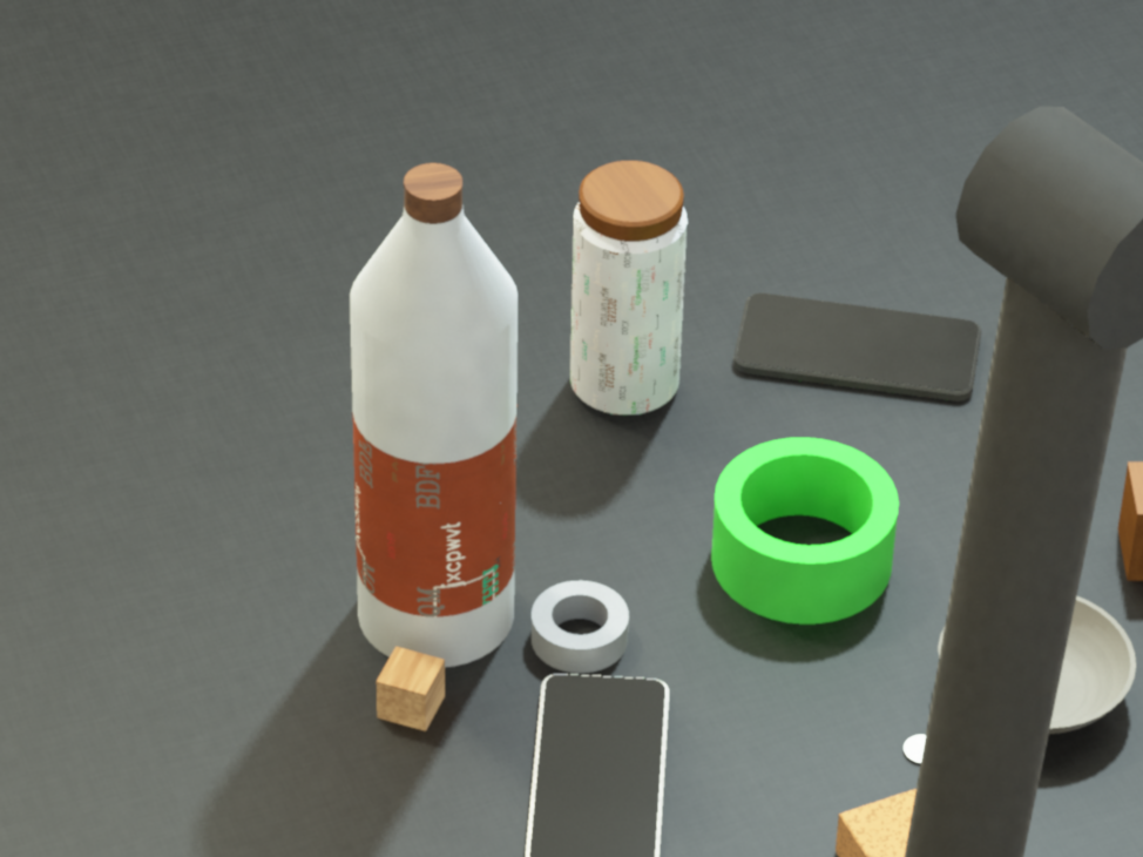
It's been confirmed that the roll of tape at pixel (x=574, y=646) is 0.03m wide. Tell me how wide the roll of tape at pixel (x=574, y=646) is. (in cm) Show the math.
True size ~ 3.0 cm (from the question)
So the width is 3.0 cm.
